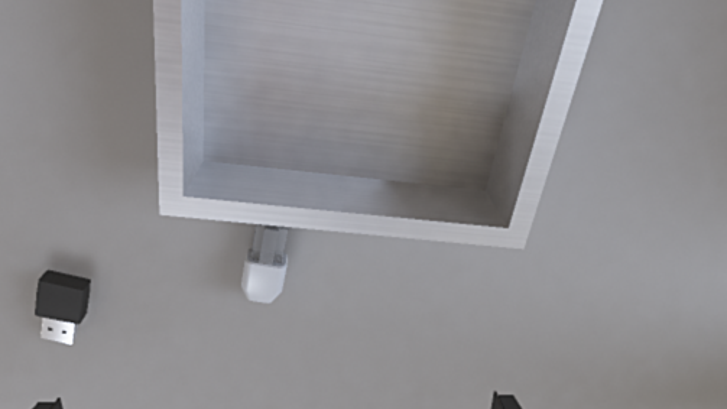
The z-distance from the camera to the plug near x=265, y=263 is 193 millimeters.
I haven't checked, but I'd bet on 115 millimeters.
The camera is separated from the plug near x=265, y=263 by 193 millimeters.
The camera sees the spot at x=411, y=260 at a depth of 209 millimeters.
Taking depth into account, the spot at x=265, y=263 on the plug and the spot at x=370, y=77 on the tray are 77 millimeters apart.
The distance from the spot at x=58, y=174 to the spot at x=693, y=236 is 241 millimeters.
